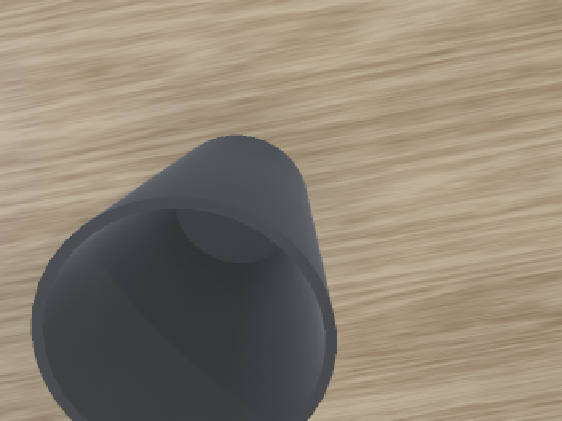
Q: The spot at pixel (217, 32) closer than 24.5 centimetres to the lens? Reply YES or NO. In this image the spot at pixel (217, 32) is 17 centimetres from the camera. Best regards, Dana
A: YES.
